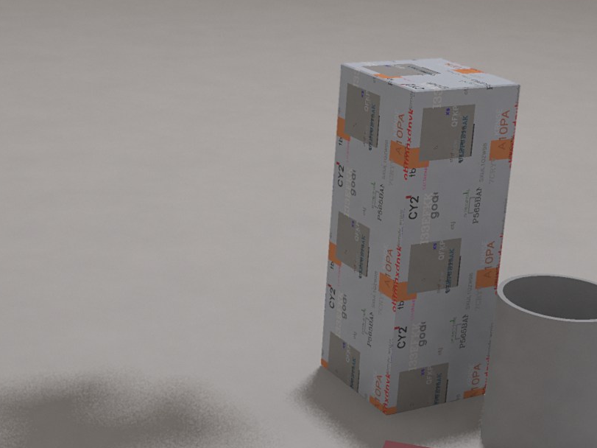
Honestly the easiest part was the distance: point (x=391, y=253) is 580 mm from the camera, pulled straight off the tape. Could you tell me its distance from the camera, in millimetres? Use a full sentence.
Measured from the camera, point (x=391, y=253) is 580 mm away.
